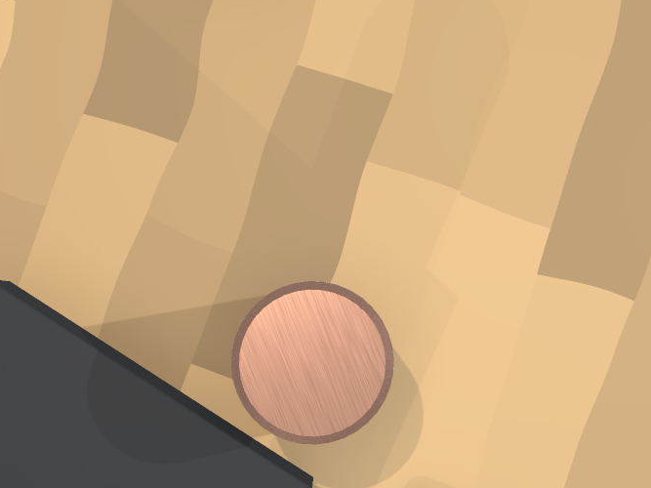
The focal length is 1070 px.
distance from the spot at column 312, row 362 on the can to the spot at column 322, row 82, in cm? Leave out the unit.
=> 18.8
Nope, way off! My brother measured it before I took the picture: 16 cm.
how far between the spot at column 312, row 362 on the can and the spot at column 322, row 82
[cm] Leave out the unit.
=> 16
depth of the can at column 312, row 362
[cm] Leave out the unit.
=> 40.8
